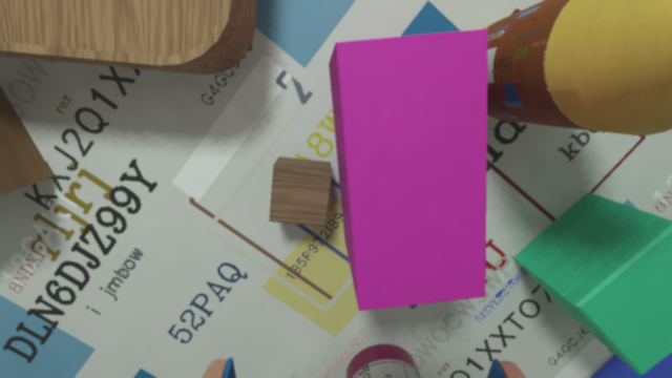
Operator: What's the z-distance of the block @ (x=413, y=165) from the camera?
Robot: approximately 13.4 centimeters
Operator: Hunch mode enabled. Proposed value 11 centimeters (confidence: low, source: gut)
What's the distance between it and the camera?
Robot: approximately 13.4 centimeters
